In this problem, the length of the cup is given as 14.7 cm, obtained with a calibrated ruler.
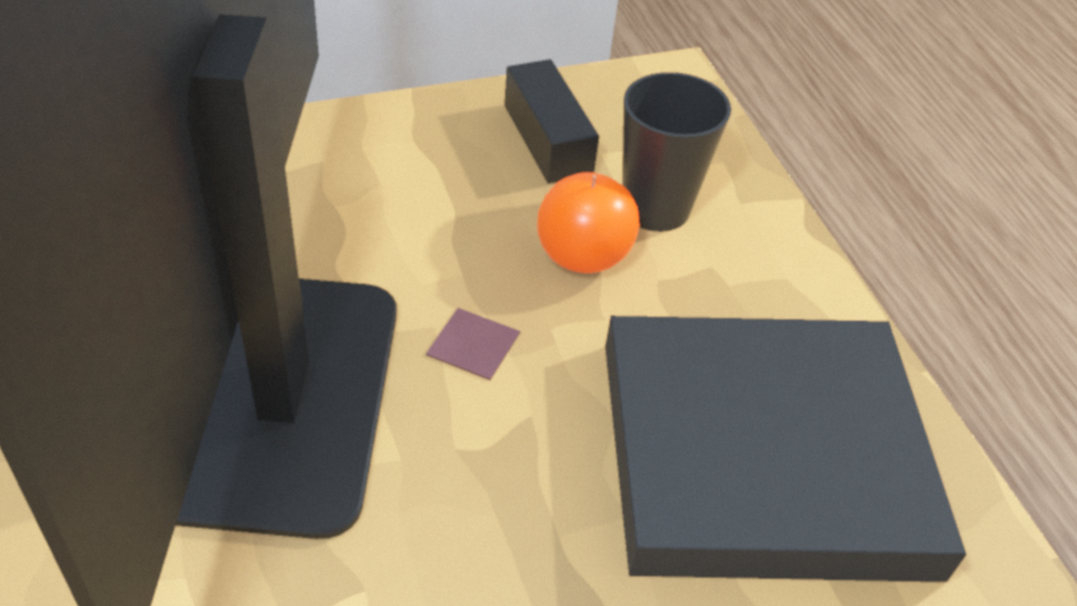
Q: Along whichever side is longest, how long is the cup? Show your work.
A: True span ≈ 14.7 cm (from the question)
No estimate is needed, so the answer is 14.7 cm.
